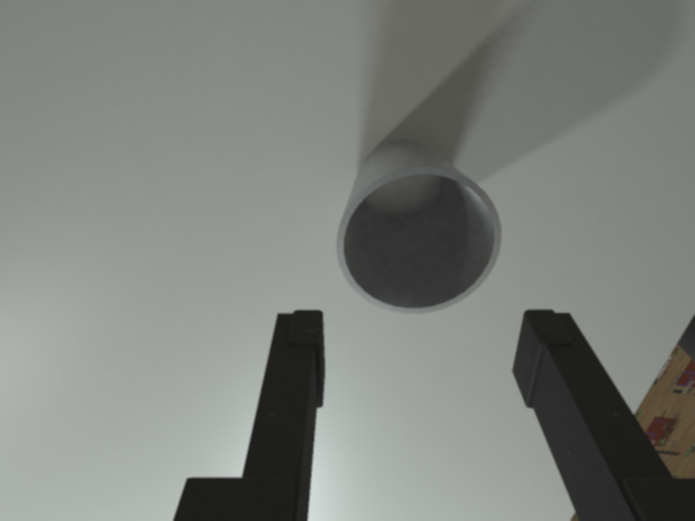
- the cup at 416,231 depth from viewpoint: 0.277 meters
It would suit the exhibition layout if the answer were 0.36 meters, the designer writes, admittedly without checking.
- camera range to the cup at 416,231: 0.277 meters
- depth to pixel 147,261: 0.304 meters
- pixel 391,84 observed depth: 0.256 meters
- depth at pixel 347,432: 0.376 meters
